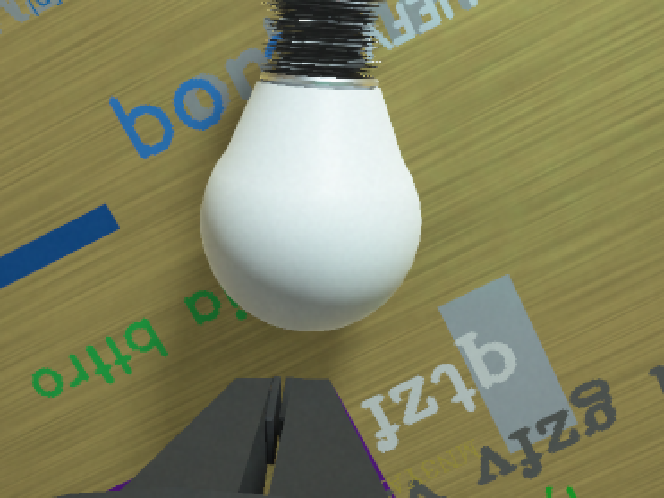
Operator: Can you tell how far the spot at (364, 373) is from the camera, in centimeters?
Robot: 18.9 centimeters
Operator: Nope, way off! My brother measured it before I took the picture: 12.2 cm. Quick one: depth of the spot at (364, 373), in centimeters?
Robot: 12.2 centimeters
